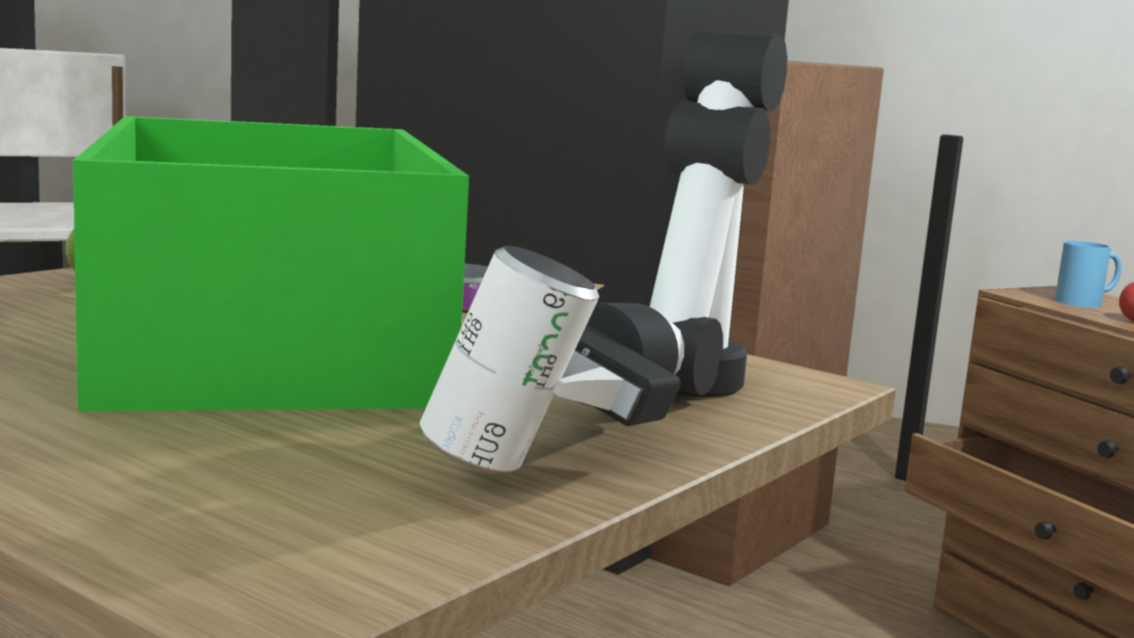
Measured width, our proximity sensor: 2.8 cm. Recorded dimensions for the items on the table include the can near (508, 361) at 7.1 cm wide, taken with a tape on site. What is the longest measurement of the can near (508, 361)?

14.8 cm

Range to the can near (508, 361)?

79.7 cm

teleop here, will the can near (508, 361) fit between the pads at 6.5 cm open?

No

